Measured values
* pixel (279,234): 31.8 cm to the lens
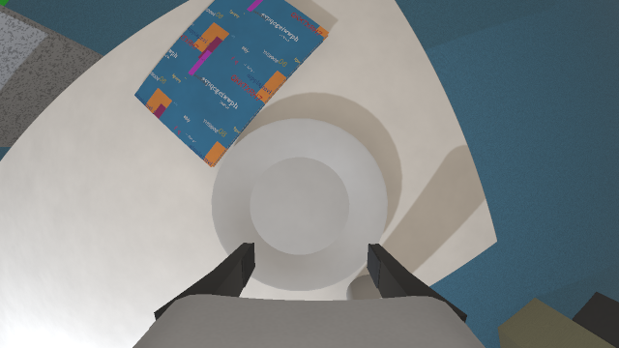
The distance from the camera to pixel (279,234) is 31.8 cm.
